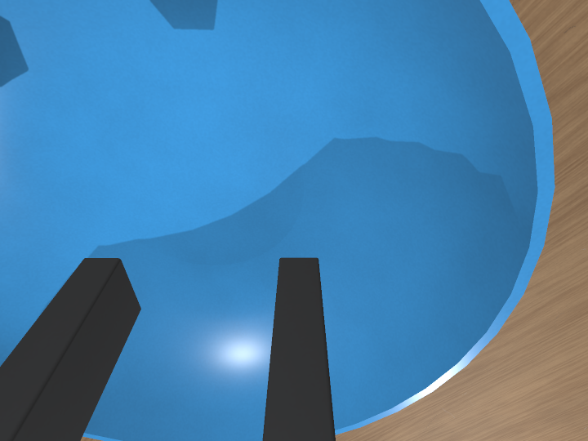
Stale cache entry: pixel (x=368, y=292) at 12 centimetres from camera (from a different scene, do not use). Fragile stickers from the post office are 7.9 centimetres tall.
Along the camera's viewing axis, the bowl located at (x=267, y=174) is 12.1 centimetres out.
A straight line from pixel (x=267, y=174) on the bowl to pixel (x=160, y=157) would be 3.4 centimetres long.
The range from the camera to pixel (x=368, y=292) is 13.1 centimetres.
